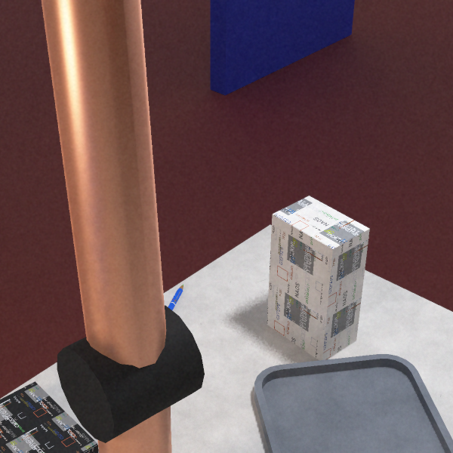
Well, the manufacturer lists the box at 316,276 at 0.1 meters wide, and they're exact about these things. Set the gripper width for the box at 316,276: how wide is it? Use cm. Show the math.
True size ~ 10.0 cm (from the question)
There's nothing to calculate: the width is 10.0 cm.
